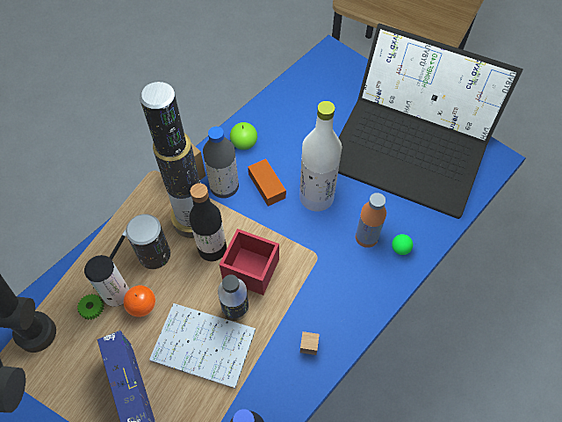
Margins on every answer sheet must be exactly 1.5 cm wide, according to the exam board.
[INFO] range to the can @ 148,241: 107.5 cm.
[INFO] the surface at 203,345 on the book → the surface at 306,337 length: 19.7 cm.
